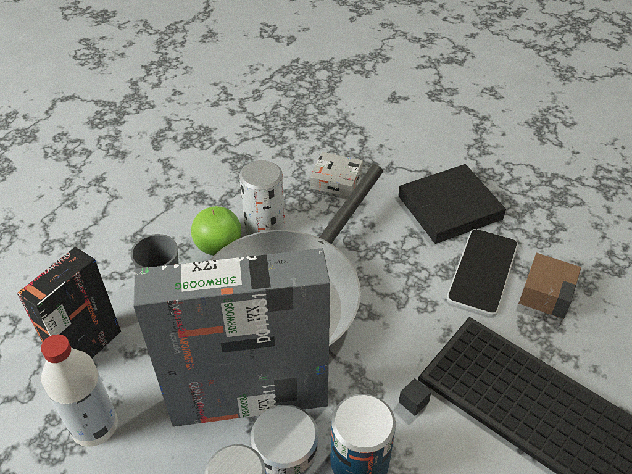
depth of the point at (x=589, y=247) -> Looks like 1132 mm.
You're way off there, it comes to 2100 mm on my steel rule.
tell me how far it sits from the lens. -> The answer is 2100 mm.
